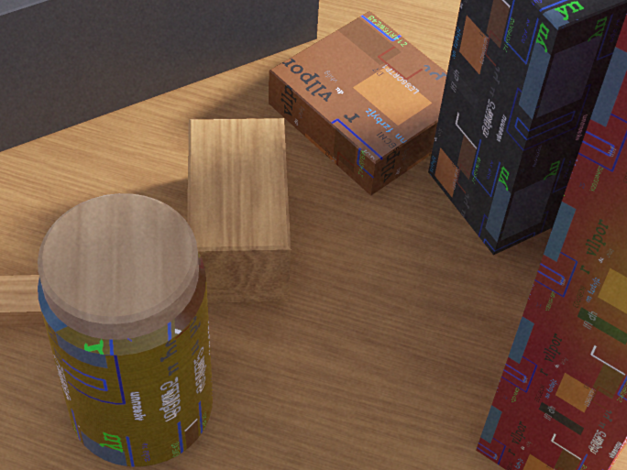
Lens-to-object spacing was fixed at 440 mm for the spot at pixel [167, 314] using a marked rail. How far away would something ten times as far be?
4400 mm
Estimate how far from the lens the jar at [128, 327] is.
434 mm
